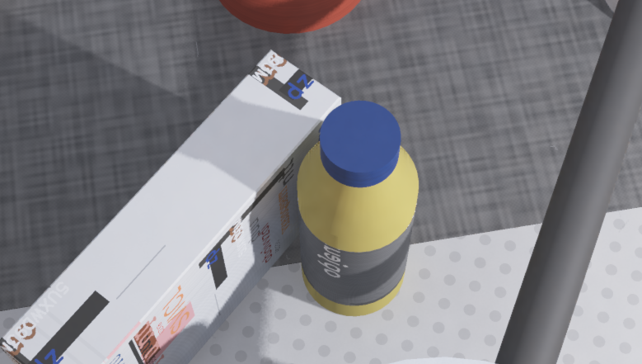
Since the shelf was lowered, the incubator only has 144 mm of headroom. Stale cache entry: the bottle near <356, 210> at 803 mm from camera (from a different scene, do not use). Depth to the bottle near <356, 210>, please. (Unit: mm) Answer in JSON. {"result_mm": 456}
